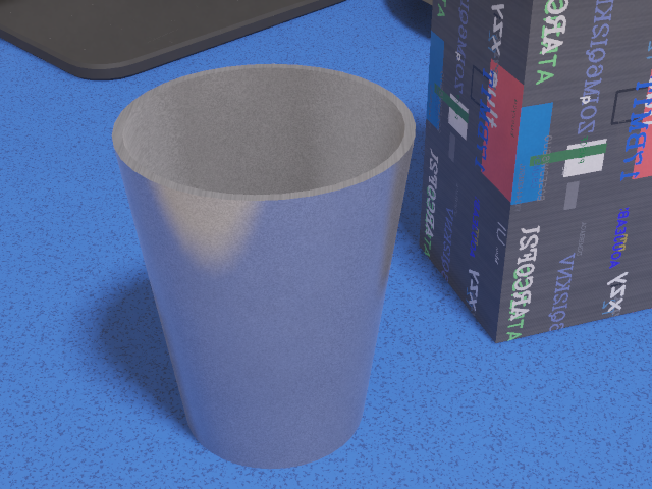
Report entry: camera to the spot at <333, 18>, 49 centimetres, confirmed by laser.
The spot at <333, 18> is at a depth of 49 centimetres.
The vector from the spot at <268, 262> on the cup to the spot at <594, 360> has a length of 11 centimetres.
